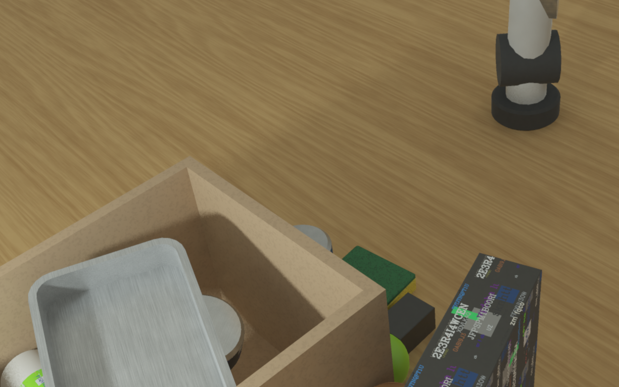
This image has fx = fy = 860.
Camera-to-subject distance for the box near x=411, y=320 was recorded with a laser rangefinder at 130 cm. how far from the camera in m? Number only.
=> 1.3
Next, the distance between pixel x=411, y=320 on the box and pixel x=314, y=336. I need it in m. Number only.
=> 0.361
